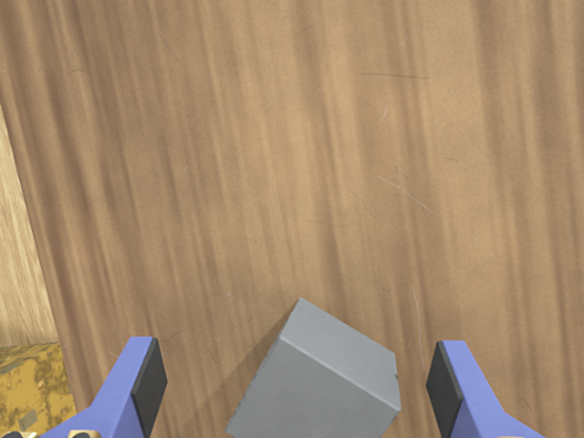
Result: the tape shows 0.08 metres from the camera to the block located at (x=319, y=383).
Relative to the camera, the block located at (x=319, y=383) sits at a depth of 0.08 metres.
